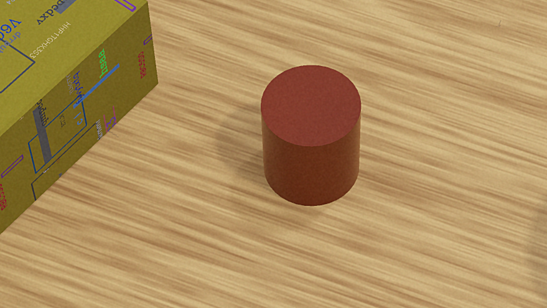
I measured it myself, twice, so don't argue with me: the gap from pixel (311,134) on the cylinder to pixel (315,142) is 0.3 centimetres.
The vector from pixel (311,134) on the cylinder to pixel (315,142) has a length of 0.3 centimetres.
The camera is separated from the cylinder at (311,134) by 48.9 centimetres.
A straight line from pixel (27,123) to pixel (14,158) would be 1.2 centimetres long.
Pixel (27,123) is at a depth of 48.7 centimetres.
